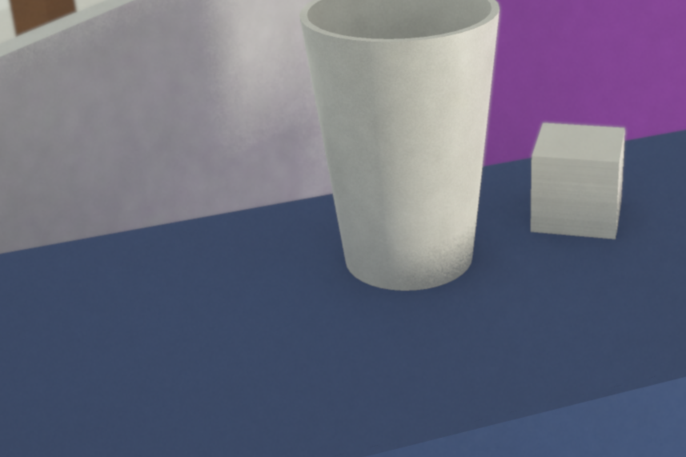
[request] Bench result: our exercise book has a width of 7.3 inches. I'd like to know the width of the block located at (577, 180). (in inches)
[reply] 1.5 inches
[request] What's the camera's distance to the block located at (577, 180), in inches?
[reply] 18.7 inches
